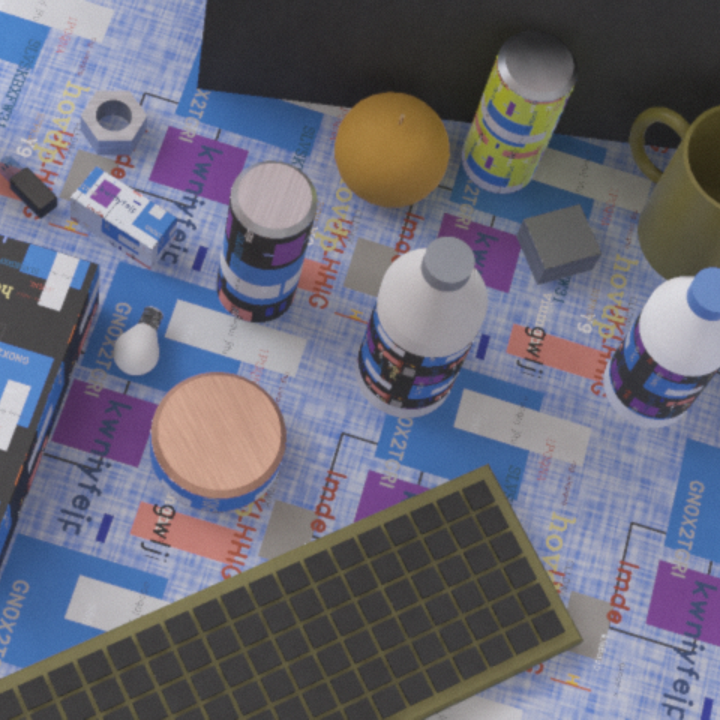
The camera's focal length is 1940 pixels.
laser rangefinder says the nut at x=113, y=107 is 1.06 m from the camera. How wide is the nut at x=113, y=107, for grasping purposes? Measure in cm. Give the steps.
Distance from the camera ~ 106.0 cm, as given
Edges: (81, 123), (146, 123)
Apparent size = 146 - 81 = 65 px
Real size = distance from the camera * apparent size / focal length = 106.0 * 65 / 1940 = 3.6 cm
